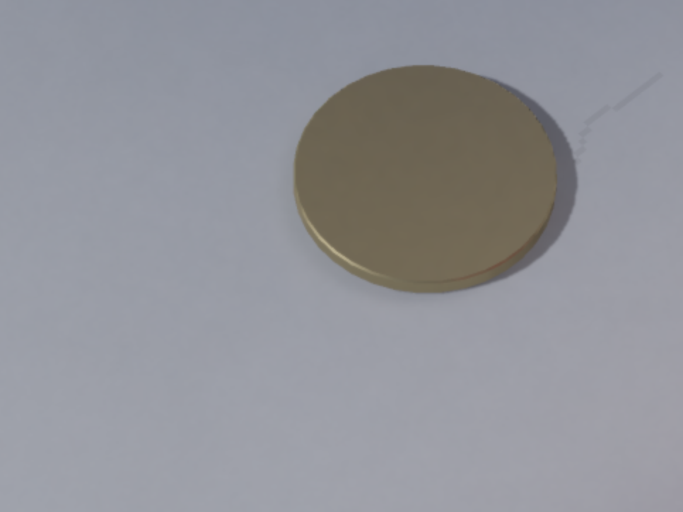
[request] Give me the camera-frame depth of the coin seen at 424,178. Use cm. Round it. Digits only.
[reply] 44
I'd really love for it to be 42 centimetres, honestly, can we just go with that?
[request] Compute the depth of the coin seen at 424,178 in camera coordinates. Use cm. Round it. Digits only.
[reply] 44
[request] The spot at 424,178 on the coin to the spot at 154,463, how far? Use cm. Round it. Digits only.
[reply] 4
